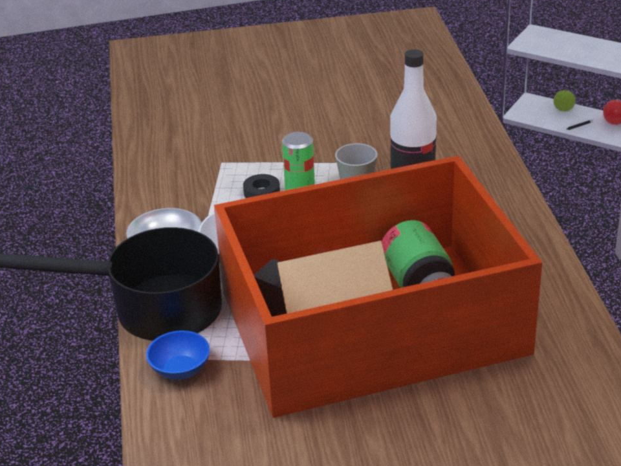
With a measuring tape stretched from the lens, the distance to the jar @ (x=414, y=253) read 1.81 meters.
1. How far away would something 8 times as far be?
14.48 meters.
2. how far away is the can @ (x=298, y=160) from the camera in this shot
About 2.01 meters.
